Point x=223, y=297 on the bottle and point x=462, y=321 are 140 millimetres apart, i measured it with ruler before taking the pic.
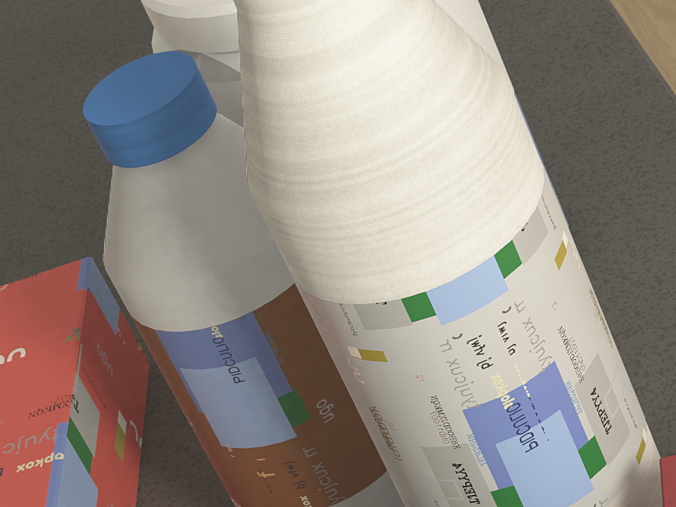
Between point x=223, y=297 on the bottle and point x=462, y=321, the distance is 140 millimetres.
